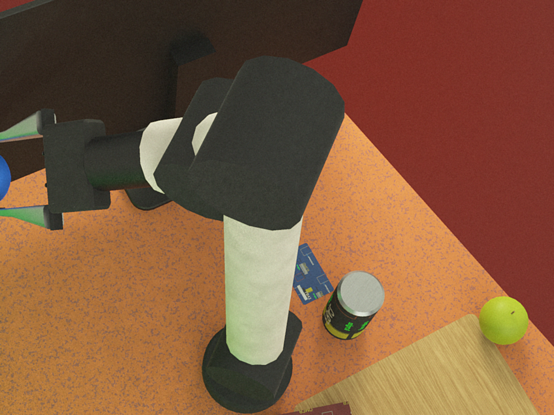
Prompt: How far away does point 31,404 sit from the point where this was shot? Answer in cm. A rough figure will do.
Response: around 124 cm

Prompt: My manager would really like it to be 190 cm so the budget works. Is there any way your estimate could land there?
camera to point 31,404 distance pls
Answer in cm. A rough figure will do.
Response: around 124 cm

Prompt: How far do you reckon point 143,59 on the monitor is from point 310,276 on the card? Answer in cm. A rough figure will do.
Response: around 42 cm

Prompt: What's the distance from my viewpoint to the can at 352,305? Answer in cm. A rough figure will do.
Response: around 123 cm

